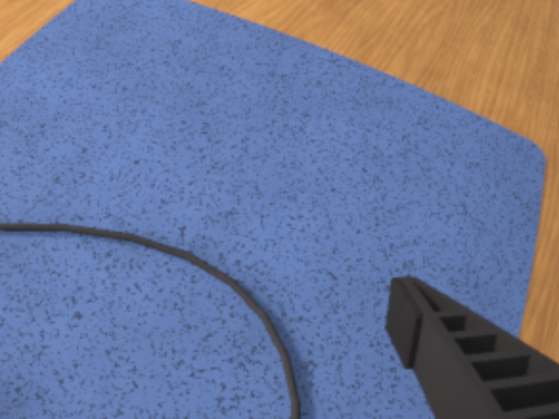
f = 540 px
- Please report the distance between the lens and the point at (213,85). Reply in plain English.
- That's 28cm.
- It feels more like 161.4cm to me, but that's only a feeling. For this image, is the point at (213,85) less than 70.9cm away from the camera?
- Yes
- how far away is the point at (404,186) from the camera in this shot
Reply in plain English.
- Its depth is about 25.9cm.
